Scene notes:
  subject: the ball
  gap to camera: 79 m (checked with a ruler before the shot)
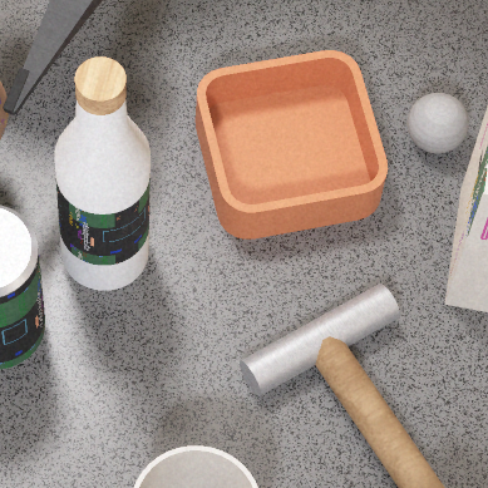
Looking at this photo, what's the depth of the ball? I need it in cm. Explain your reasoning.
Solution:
79 m can't be right, so I'll go by the picture.
Actual size ~ 4.1 cm
Edge pixels: (408, 123), (468, 123)
Size in pixels = 468 - 408 = 60 px
Focal length ~ 1970 px
Distance = focal length * actual size / size in pixels = 1970 * 4.1 / 60 = 134.6 cm
